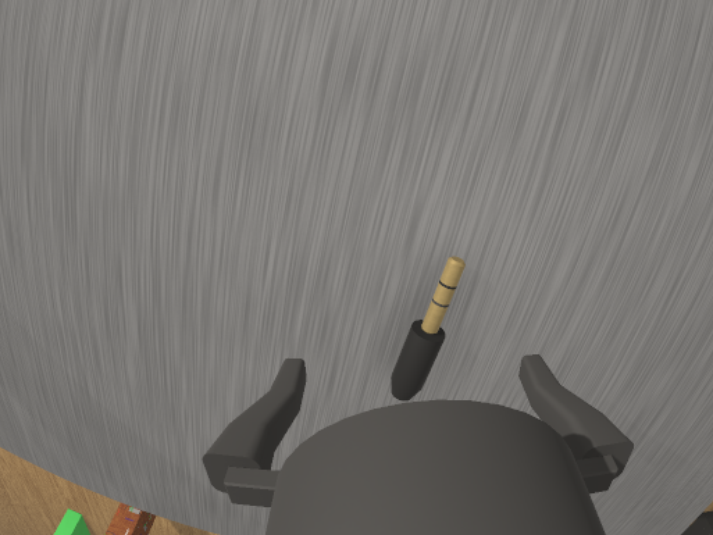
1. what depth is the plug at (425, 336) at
0.163 m.
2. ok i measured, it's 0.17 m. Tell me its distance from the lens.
0.17 m.
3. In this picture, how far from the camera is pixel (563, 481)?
0.07 m.
